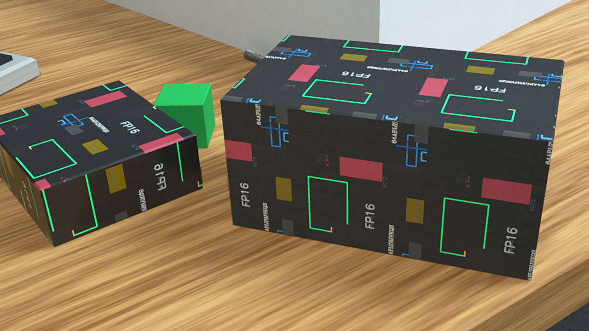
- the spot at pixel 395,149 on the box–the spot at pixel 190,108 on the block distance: 131mm
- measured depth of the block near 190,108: 355mm
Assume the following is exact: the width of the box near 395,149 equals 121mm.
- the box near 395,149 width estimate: 121mm
